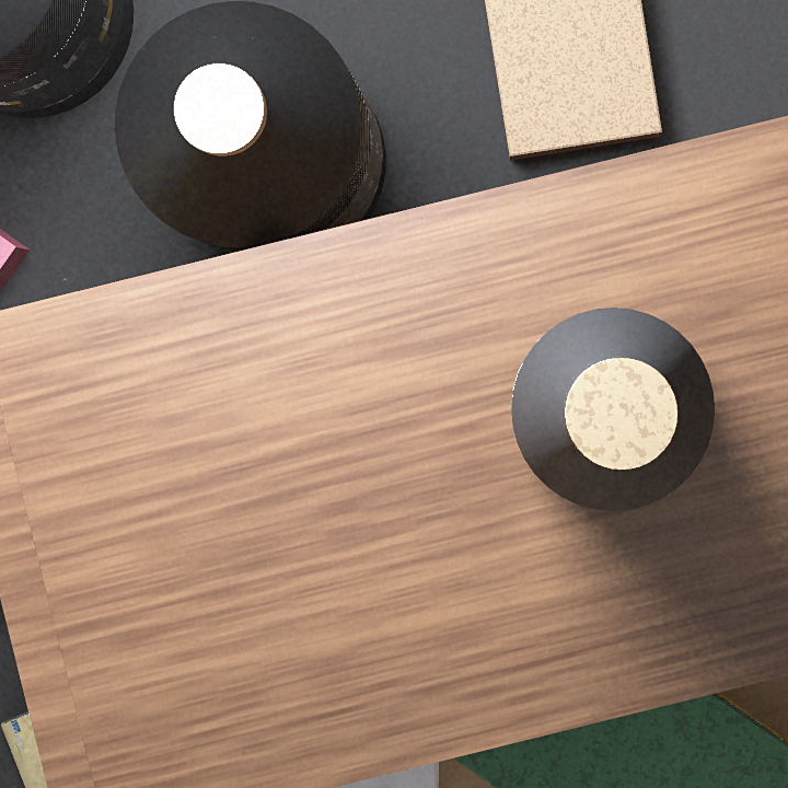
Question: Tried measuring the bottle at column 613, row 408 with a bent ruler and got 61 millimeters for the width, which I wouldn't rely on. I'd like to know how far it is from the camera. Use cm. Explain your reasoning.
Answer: Physical size ≈ 5.9 cm
Edges: (541, 337), (684, 480)
Apparent size = √((684 - 541)² + (480 - 337)²) = 202 px
Focal length ≈ 3580 px
Distance from the camera = focal length · physical size / apparent size = 3580 · 5.9 / 202 = 104.6 cm
